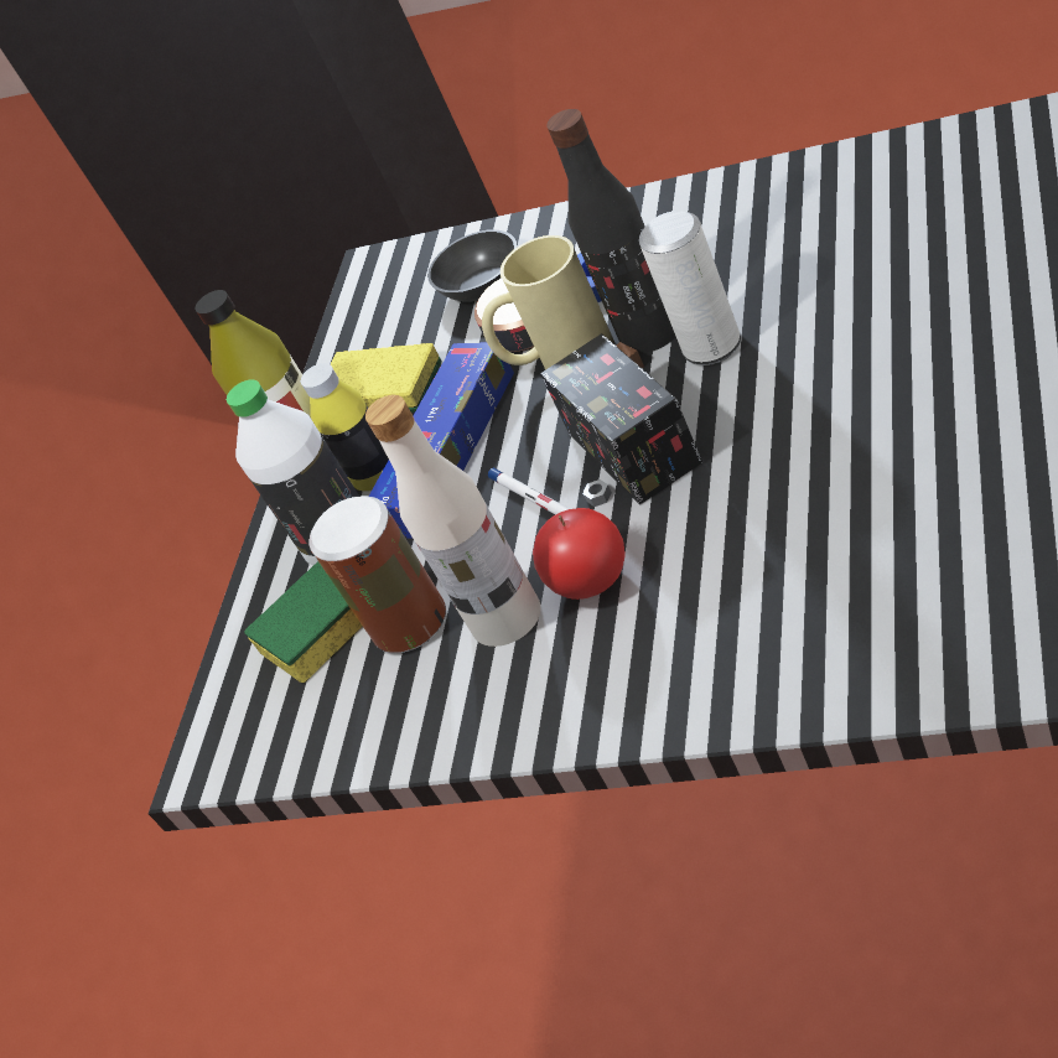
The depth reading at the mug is 1397 mm.
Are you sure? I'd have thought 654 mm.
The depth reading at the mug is 1397 mm.
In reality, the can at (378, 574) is 64 mm wide.
